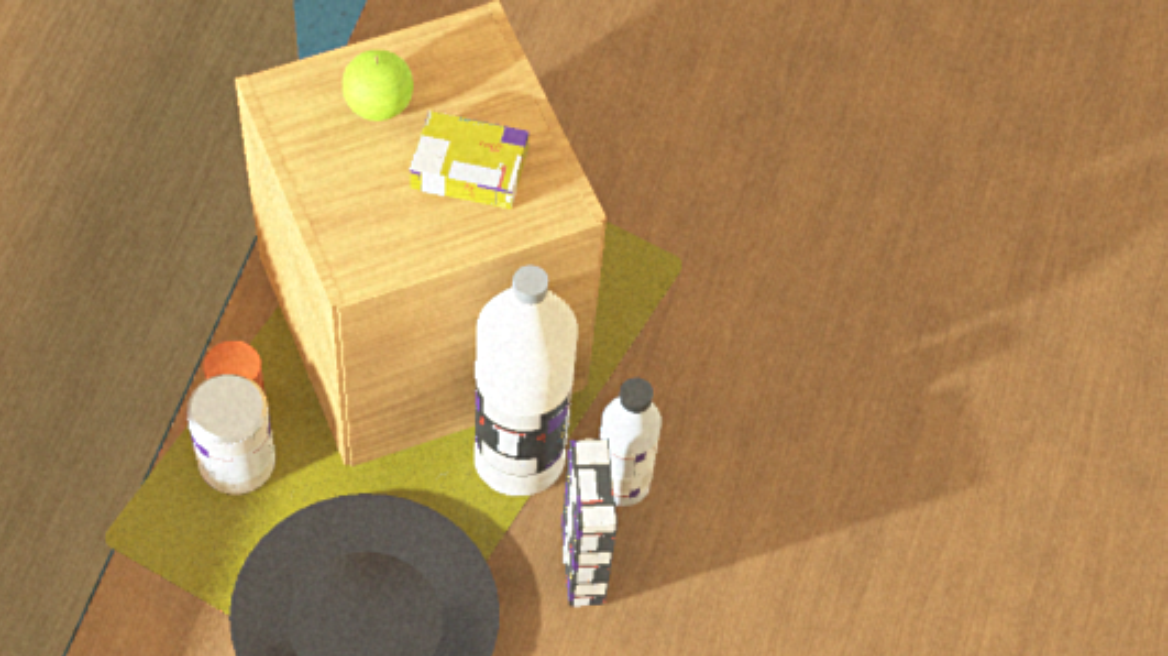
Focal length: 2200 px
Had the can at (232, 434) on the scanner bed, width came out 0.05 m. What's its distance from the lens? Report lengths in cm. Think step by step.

Real span = 5.0 cm (your figure)
Edge pixels: (195, 441), (268, 426)
Span in pixels = sqrt((268 - 195)^2 + (441 - 426)^2) = 75 px
Depth = focal length * real span / span in pixels = 2200 * 5.0 / 75 = 146.7 cm
